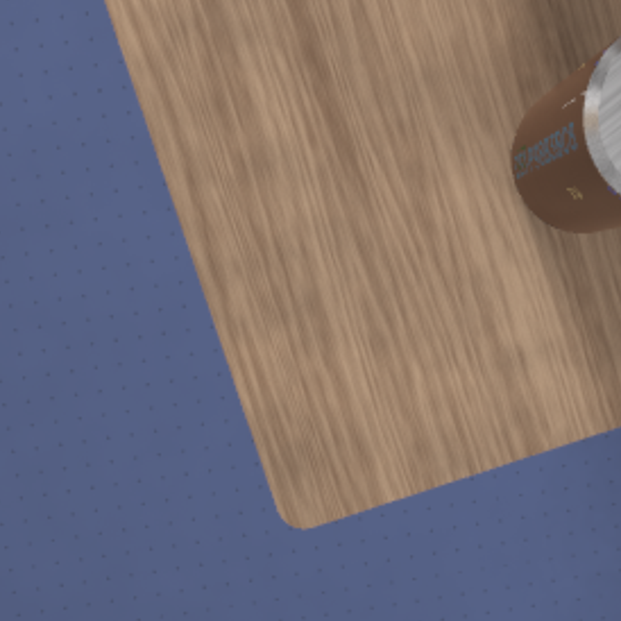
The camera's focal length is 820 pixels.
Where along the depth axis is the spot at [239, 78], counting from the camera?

roughly 41.5 centimetres

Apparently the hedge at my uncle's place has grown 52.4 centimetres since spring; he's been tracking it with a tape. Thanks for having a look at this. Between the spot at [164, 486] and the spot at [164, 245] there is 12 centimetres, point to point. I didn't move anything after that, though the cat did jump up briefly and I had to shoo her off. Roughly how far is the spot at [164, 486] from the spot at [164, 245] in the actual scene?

12 centimetres

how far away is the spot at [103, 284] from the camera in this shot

roughly 40.6 centimetres

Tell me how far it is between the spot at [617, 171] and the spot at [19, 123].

roughly 27.4 centimetres

